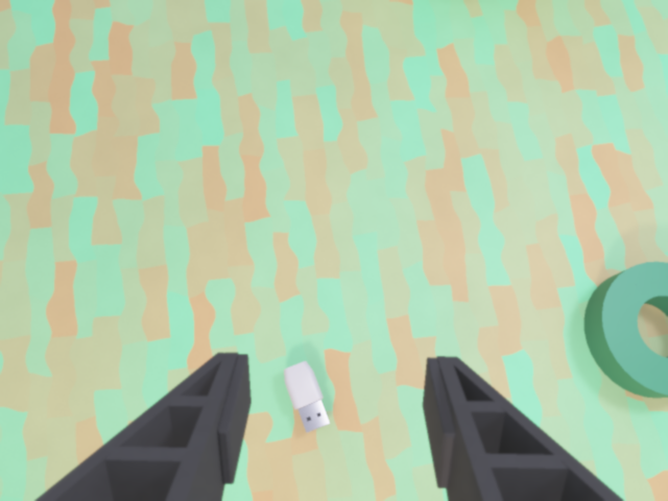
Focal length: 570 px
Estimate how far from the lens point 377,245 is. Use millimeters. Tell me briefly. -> Maybe 310 millimeters.
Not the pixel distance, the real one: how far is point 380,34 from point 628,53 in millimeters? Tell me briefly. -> roughly 158 millimeters
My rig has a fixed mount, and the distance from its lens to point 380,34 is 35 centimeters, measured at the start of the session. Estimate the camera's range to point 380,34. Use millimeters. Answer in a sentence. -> That's given as 350 millimeters.
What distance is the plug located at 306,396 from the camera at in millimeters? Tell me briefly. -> 274 millimeters from the camera.
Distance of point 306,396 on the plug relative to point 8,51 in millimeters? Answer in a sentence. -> It comes to 260 millimeters.
